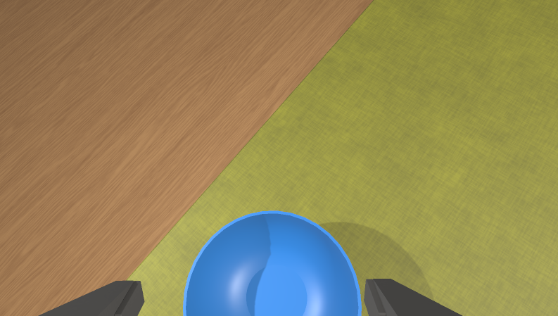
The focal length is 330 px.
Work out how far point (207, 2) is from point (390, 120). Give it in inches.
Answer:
about 61.6 inches
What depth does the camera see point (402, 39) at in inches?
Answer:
about 19.2 inches
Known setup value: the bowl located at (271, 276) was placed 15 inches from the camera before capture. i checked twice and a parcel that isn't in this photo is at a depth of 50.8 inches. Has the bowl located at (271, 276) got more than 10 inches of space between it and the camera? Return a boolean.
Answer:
true
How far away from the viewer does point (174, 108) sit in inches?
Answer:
about 58.6 inches
